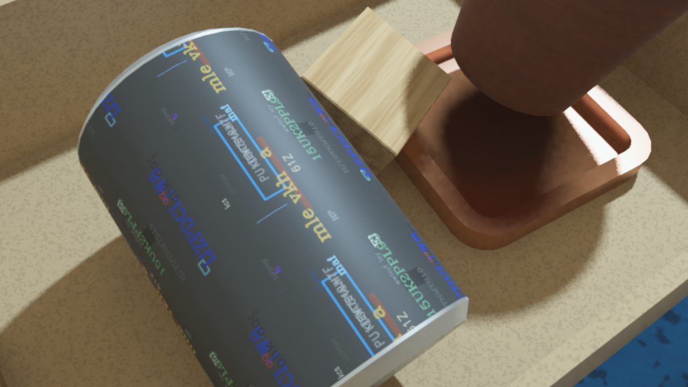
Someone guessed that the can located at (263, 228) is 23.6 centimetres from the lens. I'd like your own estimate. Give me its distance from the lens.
It's 17 centimetres away.
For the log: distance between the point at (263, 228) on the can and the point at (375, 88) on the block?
That's roughly 9.6 centimetres.
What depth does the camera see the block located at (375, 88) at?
Maybe 24.7 centimetres.
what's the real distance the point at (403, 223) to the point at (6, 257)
~15.6 centimetres
